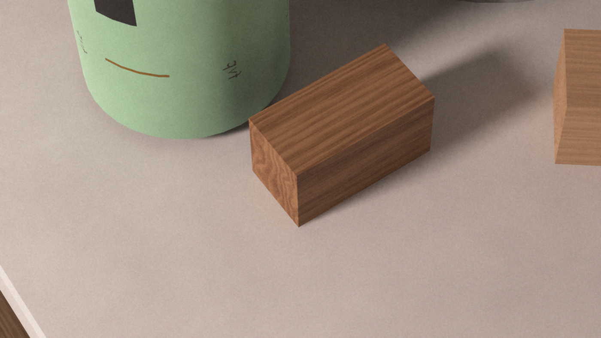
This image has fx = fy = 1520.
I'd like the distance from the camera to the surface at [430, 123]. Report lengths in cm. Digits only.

60.4

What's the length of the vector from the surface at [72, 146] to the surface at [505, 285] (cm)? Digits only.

18.5

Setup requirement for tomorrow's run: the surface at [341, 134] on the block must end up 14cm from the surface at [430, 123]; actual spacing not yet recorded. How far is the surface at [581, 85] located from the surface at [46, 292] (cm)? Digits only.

22.2

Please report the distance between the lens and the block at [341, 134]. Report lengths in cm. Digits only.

58.1

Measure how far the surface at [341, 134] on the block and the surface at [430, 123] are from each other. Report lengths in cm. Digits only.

4.3

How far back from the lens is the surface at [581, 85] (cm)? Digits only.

58.9

